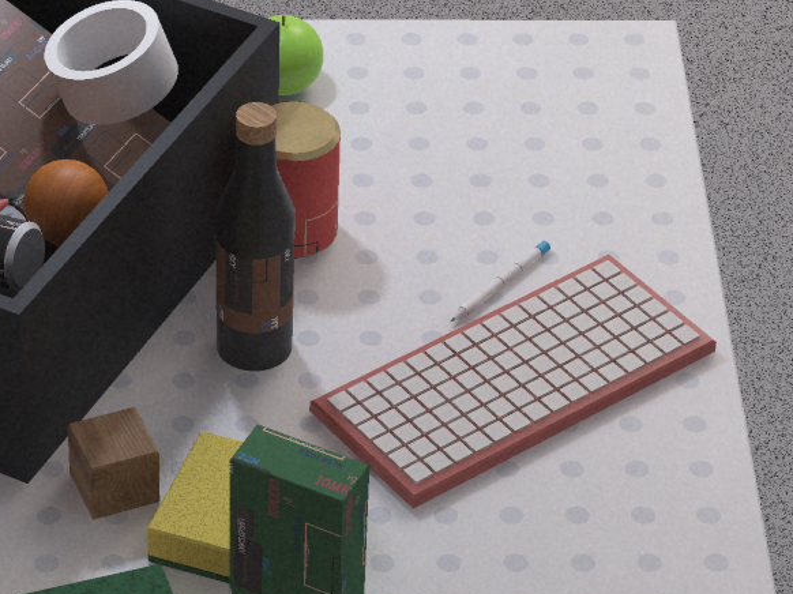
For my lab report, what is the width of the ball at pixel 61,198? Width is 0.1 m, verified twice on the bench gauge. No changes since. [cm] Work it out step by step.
Actual size ≈ 10.0 cm, as given
No estimate is needed, so the answer is 10.0 cm.
